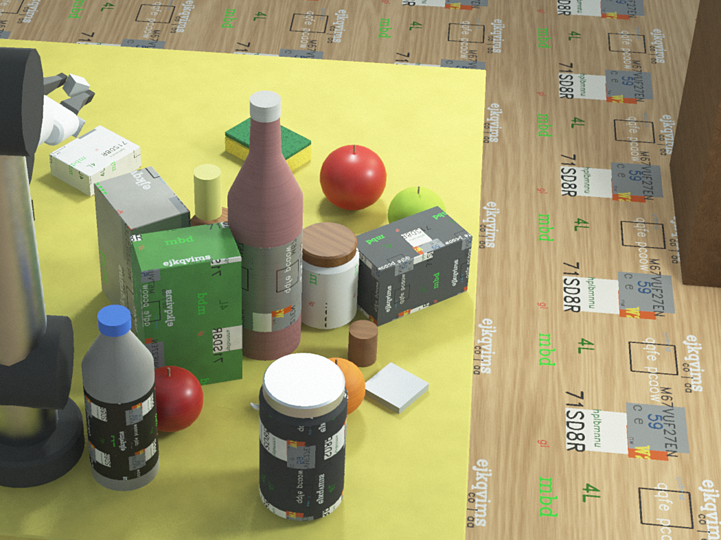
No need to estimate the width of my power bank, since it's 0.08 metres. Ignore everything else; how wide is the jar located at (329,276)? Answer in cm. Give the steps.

Distance from the camera ~ 174.2 cm
Edges: (302, 275), (358, 276)
Size in the image = sqrt((358 - 302)**2 + (276 - 275)**2) = 56 px
Focal length ~ 1660 px
Actual size = distance from the camera * size in the image / focal length = 174.2 * 56 / 1660 = 5.9 cm
